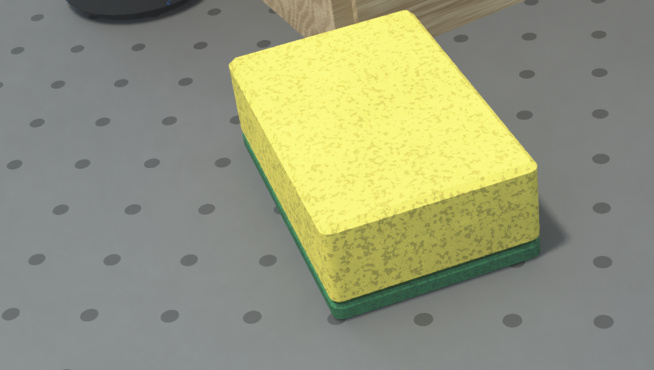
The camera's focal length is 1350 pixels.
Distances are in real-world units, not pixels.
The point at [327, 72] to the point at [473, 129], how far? 6 centimetres
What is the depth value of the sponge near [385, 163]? 39.7 centimetres
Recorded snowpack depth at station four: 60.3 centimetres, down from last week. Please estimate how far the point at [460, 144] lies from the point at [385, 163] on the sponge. 2.3 centimetres
